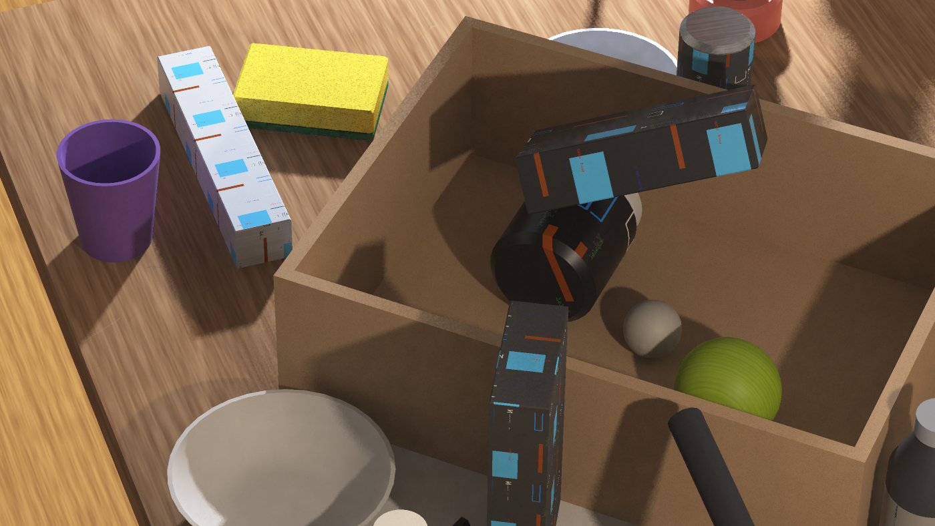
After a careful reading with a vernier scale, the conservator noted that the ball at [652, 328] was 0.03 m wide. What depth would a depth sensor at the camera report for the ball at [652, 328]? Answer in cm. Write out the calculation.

True size ≈ 3.0 cm (from the question)
Edge pixels: (623, 329), (681, 329)
Size in pixels = 681 - 623 = 58 px
Focal length ≈ 3080 px
Distance = focal length · true size / size in pixels = 3080 · 3.0 / 58 = 159.3 cm
